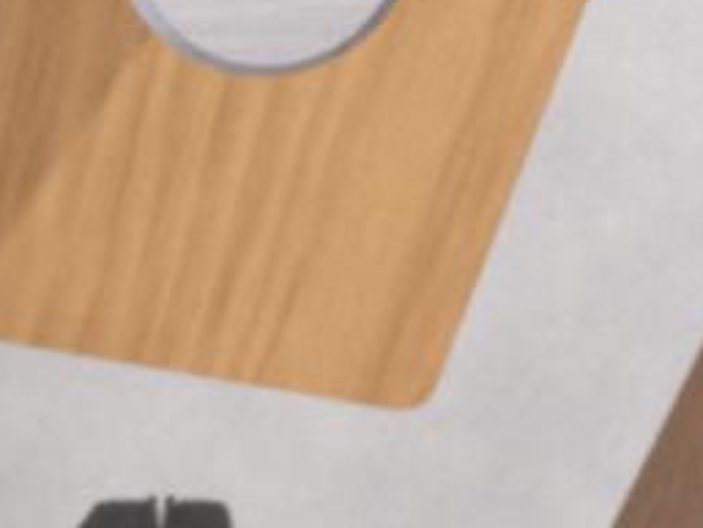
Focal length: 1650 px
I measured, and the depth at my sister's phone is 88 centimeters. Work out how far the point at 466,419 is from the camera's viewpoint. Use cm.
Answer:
51.1
